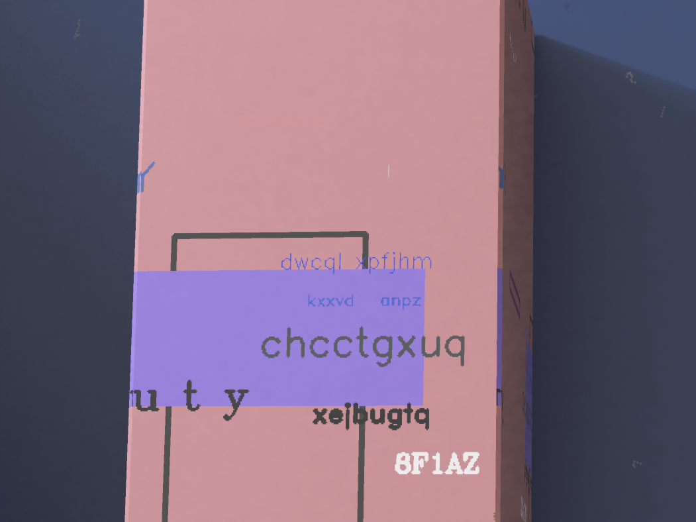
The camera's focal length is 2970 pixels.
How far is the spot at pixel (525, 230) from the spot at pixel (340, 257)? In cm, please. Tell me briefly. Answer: Somewhere around 6.5 cm.
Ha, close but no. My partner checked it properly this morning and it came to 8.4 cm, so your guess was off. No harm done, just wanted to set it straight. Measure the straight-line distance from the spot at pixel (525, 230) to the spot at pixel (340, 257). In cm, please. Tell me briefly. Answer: Based on your figure, 8.4 cm.
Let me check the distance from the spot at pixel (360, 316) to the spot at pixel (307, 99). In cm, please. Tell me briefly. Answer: Straight line: 5.3 cm.
